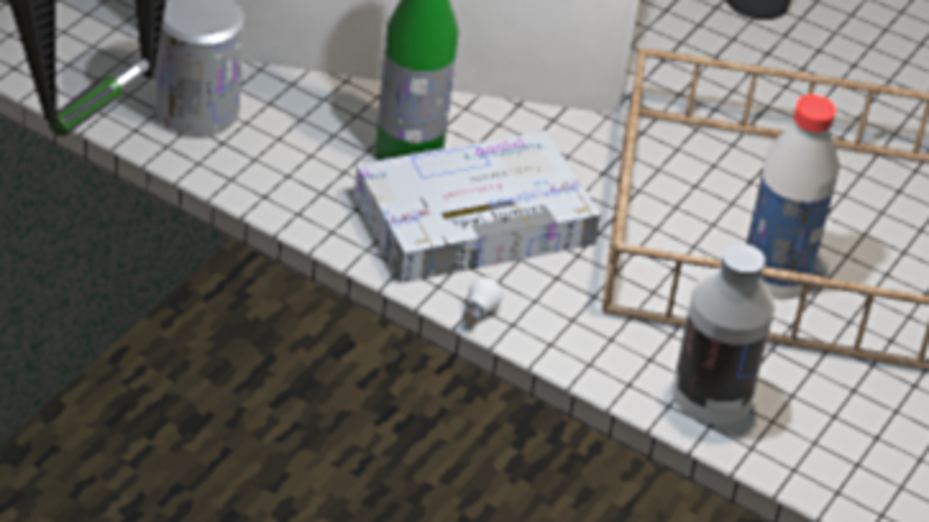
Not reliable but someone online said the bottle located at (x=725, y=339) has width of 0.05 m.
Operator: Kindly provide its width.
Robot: Around 0.06 m.
